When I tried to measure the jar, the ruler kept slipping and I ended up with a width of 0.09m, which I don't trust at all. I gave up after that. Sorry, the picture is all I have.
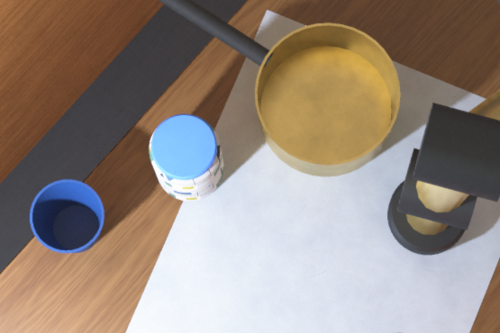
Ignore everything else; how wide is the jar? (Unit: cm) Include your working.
Distance ≈ 212.6 cm
Edge pixels: (154, 168), (220, 146)
Apparent size = √((220 - 154)² + (168 - 146)²) = 70 px
Focal length ≈ 1880 px
Real size = distance · apparent size / focal length = 212.6 · 70 / 1880 = 7.9 cm
